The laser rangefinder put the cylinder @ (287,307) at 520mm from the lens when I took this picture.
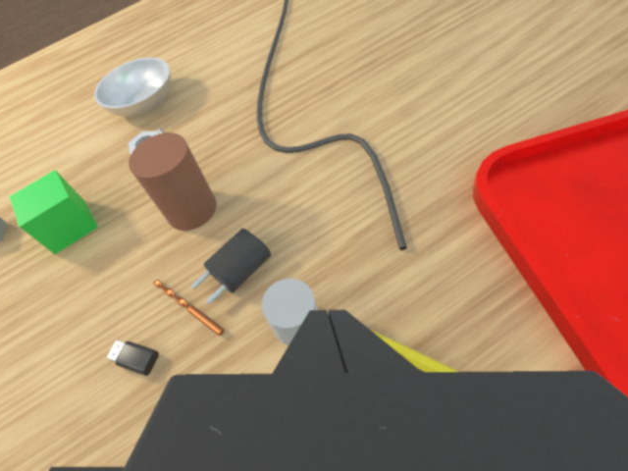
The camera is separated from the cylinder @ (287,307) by 520mm.
